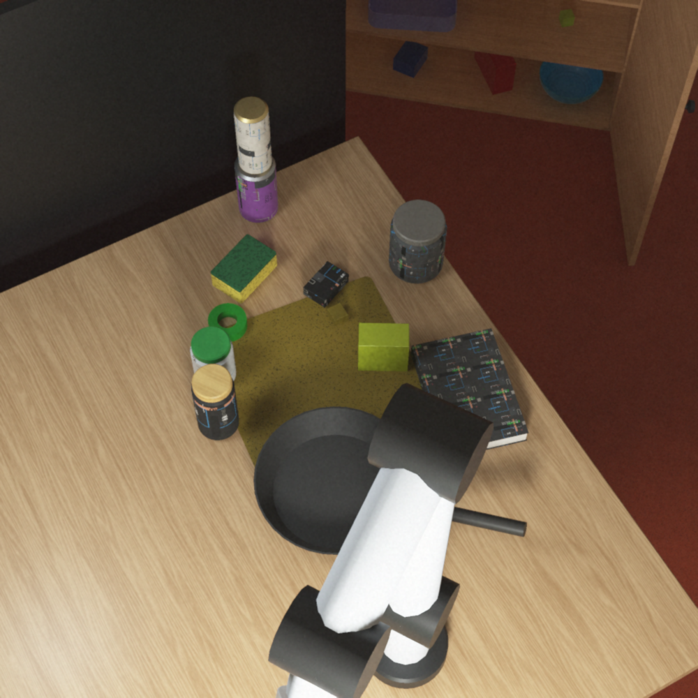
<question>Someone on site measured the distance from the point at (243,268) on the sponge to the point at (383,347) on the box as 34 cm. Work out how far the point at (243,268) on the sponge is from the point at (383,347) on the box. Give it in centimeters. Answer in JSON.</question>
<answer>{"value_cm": 34}</answer>
